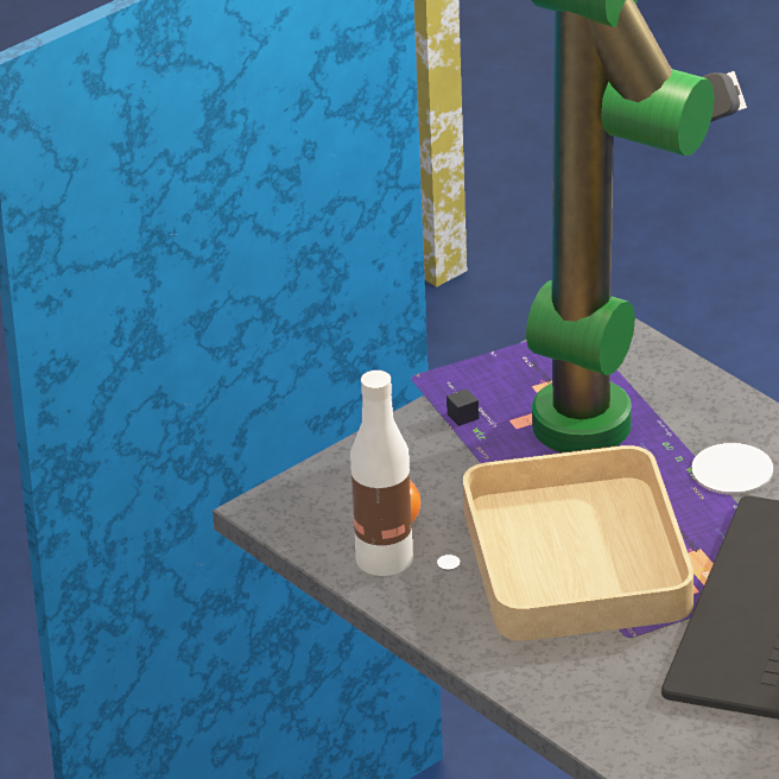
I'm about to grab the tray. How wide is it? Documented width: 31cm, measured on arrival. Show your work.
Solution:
True span = 31.0 cm (as stated)
So the width is 31.0 cm.
